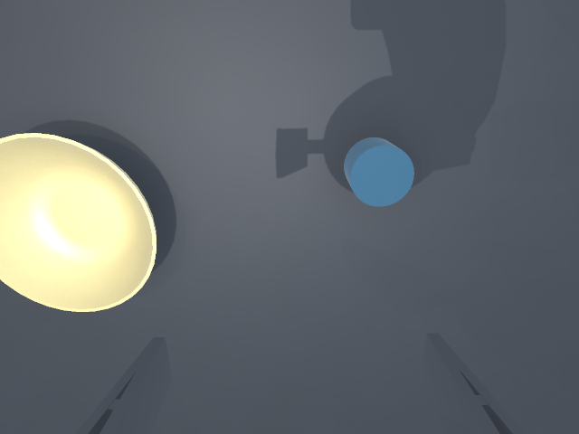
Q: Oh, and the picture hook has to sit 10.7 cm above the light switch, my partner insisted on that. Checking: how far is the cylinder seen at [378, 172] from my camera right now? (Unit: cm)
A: Around 25.6 cm.
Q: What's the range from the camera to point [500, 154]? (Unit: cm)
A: Around 28.8 cm.
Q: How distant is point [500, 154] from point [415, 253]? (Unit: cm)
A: Around 11.2 cm.
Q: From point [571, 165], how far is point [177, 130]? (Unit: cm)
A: Around 33.6 cm.
